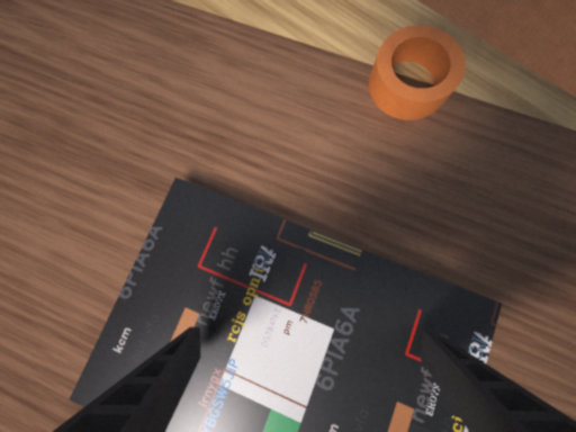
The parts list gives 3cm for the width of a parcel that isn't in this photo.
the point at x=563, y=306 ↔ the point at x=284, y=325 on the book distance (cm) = 15
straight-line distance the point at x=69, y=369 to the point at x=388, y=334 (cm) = 17
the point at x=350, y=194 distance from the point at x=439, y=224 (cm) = 5
